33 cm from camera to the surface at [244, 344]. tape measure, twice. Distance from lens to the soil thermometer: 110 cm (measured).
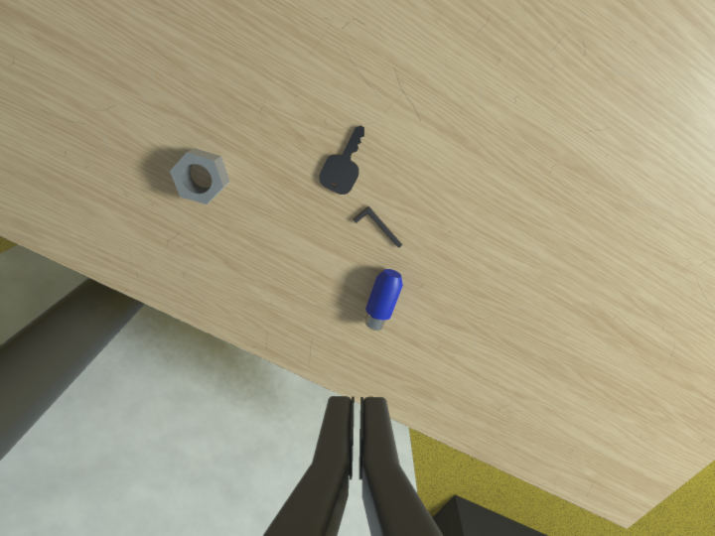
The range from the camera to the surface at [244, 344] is 33 cm.
